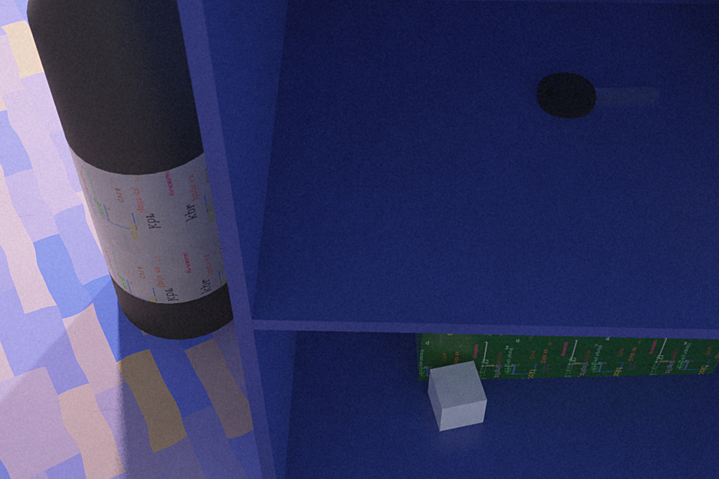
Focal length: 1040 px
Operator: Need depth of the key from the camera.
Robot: about 0.496 m
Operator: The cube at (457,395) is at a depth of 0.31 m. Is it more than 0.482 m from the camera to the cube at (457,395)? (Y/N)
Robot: N
